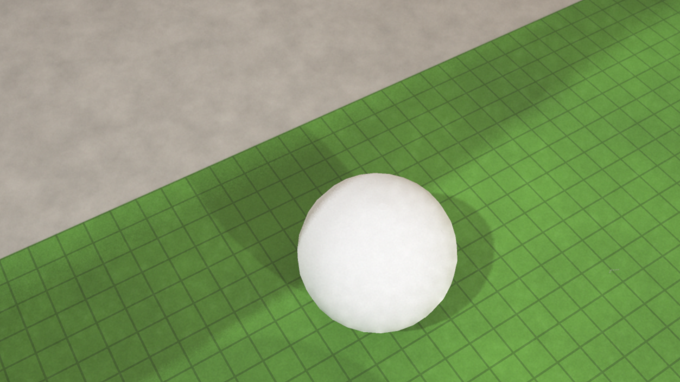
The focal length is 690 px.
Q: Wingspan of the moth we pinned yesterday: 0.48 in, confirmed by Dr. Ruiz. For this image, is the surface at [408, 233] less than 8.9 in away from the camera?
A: Yes
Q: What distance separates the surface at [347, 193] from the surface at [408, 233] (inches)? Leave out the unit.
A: 0.8
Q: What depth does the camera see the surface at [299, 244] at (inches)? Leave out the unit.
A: 8
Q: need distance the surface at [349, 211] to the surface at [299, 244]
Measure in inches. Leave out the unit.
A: 0.9
